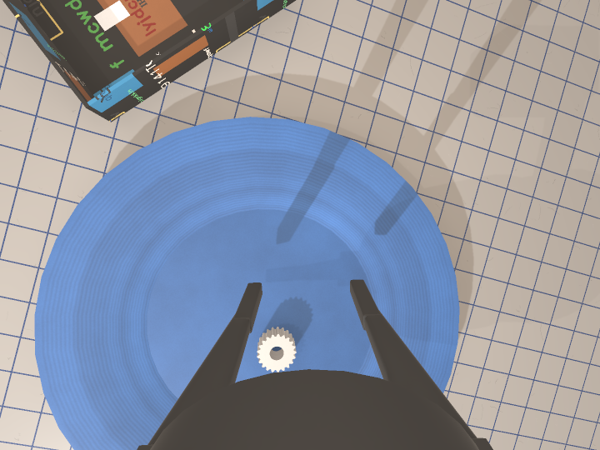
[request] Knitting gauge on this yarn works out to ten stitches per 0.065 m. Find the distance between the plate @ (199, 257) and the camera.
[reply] 0.179 m
